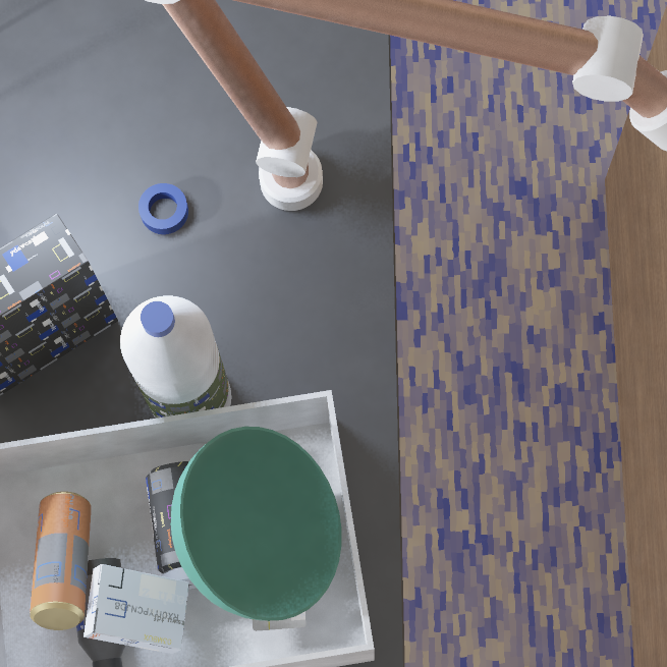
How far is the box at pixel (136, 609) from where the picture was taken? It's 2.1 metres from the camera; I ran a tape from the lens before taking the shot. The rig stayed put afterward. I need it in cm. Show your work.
Depth ≈ 210.0 cm (from the question)
There's nothing to calculate: the depth is 210.0 cm.
